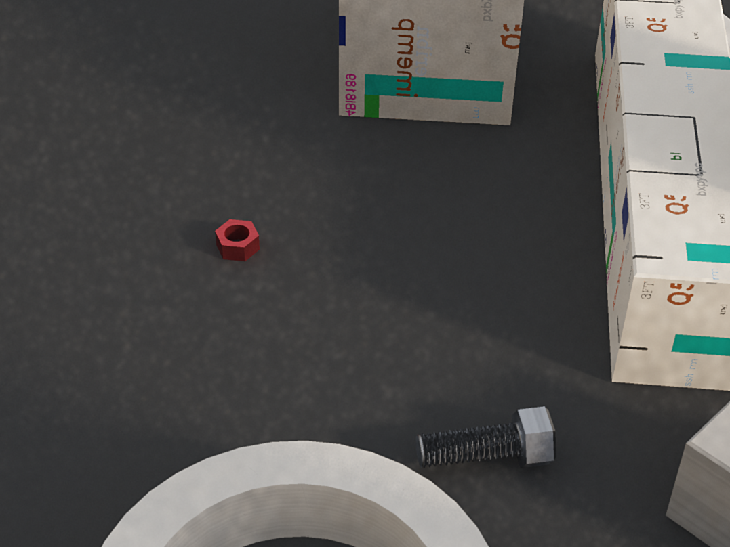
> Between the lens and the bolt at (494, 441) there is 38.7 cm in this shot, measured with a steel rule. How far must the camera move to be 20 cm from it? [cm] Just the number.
18.7
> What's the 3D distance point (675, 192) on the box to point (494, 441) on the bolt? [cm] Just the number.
9.4
